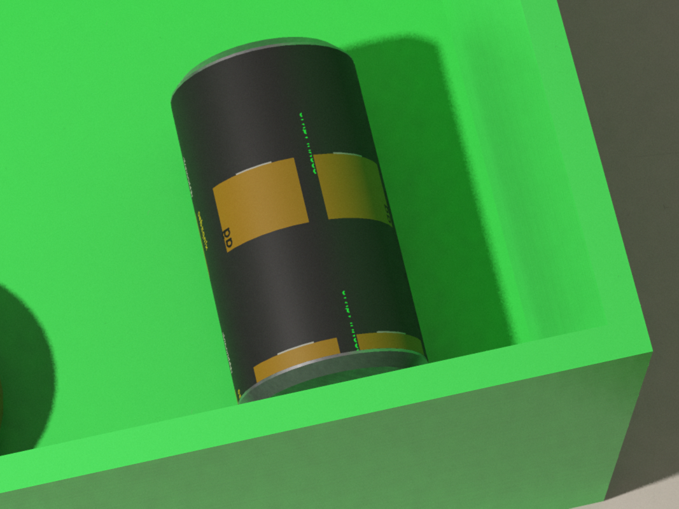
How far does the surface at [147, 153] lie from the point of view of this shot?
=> Around 1083 millimeters
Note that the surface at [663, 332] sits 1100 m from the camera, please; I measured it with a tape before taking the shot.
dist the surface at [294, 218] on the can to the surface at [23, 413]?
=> Around 125 millimeters
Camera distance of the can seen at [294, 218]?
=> Around 1005 millimeters
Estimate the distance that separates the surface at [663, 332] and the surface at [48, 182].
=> Around 226 millimeters
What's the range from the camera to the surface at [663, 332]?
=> I think there's been a mix-up: it looks like 1064 millimeters, not 1100 m.
